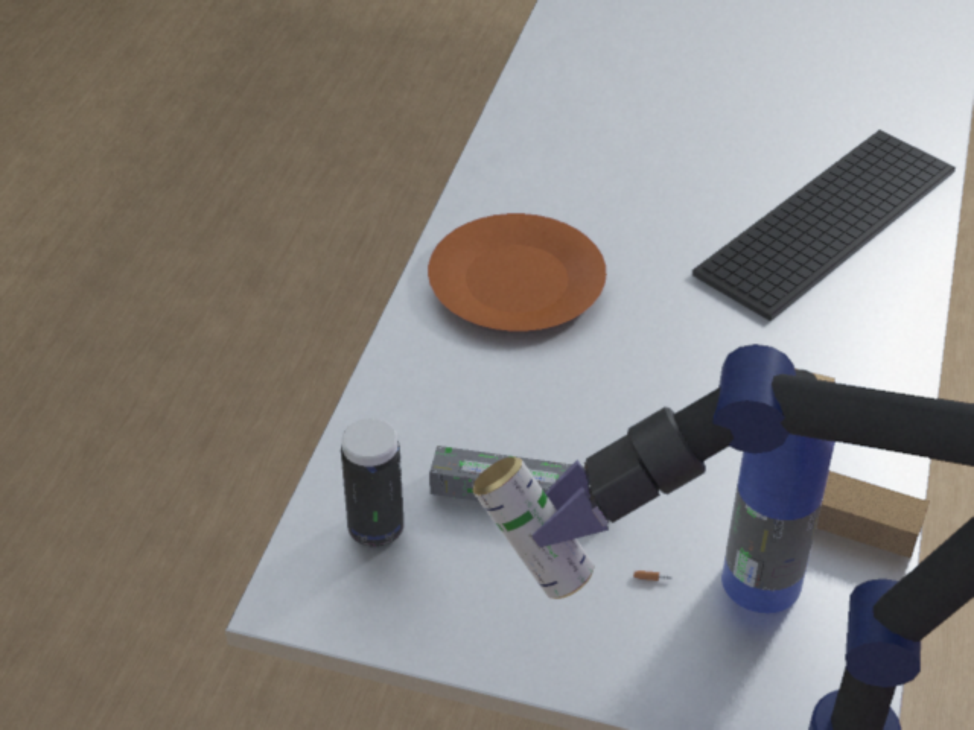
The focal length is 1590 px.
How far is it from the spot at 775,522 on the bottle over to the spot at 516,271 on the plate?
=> About 0.62m
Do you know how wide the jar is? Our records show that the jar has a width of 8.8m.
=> That 8.8m doesn't fit this picture. I'd estimate 0.06m.
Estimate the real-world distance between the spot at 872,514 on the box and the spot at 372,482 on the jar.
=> About 0.55m
